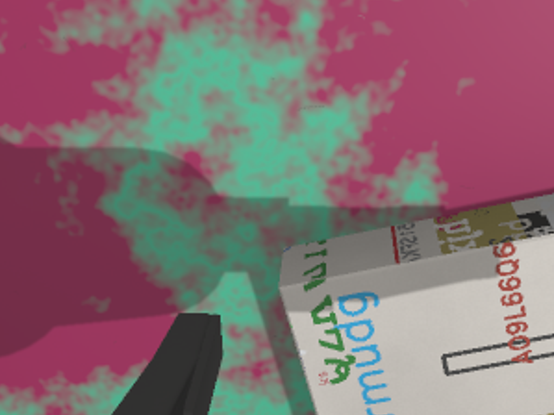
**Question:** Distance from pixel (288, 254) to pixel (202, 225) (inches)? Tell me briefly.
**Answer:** Around 1.1 in, point to point.

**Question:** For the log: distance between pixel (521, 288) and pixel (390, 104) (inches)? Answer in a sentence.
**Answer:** The distance is about 2.6 in.

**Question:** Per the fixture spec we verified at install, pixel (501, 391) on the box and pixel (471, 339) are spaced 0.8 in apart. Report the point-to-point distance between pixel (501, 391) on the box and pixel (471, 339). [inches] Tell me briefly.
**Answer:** Using the given value, 0.8 in.

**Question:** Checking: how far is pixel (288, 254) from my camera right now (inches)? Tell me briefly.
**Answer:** 9.1 in from the camera.

